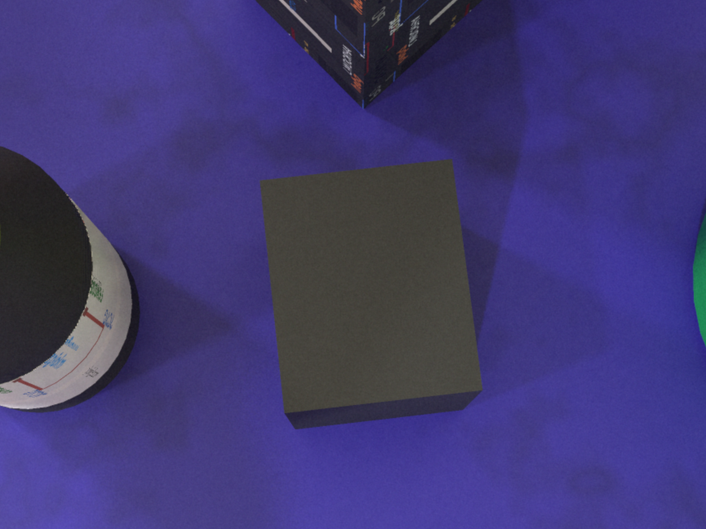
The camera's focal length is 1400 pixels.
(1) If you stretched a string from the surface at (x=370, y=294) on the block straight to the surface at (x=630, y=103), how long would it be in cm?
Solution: 11.5 cm
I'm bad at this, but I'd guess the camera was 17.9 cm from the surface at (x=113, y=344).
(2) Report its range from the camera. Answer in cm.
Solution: 35.6 cm
